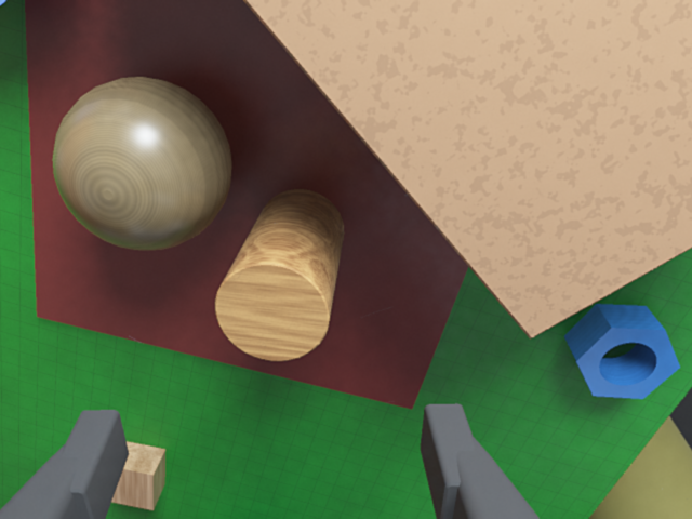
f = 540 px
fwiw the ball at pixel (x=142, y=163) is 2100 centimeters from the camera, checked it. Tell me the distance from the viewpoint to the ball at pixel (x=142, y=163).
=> 2100 centimeters can't be right. It looks like about 17.9 centimeters.
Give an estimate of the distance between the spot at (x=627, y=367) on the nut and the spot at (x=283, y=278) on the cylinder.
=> 18.4 centimeters
